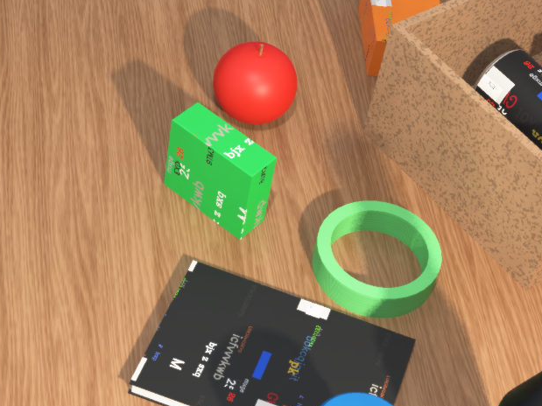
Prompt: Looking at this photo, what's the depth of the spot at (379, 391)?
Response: Relative to the camera, the spot at (379, 391) sits at a depth of 0.963 meters.

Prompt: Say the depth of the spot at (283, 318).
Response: The camera sees the spot at (283, 318) at a depth of 0.995 meters.

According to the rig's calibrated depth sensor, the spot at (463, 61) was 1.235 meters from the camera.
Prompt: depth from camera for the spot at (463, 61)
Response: The spot at (463, 61) has a depth from the camera of 1.235 meters.

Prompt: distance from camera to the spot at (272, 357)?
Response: The camera is separated from the spot at (272, 357) by 1.029 meters.

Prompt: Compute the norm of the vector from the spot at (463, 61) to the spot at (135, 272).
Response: A straight line from the spot at (463, 61) to the spot at (135, 272) would be 0.369 meters long.

